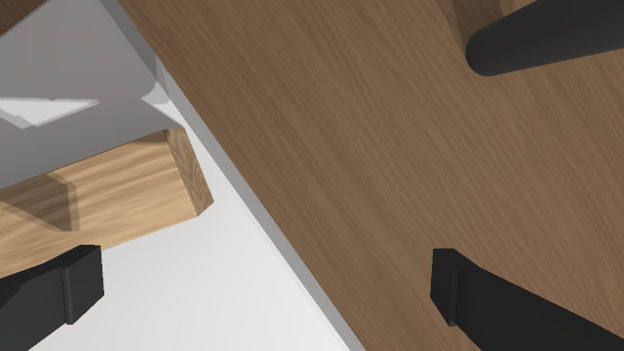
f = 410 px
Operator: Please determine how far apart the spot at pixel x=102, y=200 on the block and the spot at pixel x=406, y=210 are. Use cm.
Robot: 71
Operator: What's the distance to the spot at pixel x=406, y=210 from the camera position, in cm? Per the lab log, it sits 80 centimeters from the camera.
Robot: 80
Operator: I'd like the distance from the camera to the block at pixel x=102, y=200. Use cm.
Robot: 15
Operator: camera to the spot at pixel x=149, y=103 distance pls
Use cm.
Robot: 17
